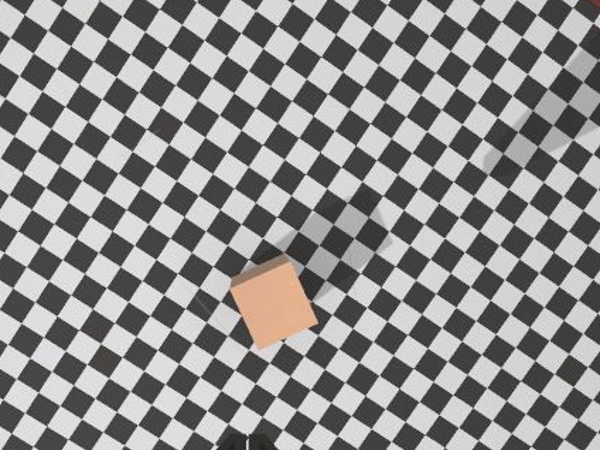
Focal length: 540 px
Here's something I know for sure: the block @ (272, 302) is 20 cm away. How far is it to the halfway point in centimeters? 10
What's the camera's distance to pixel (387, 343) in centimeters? 24
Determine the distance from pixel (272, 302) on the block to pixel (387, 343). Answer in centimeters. 6.7
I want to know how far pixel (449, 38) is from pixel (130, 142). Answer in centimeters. 14.1
